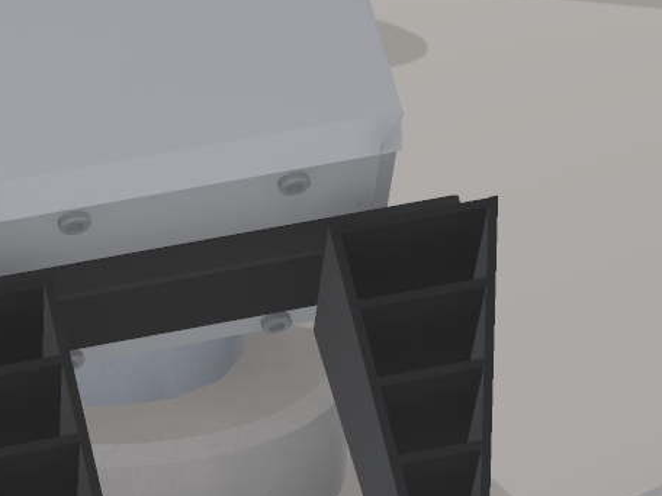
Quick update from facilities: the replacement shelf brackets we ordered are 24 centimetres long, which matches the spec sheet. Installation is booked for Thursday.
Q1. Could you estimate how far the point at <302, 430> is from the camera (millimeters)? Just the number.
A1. 1013

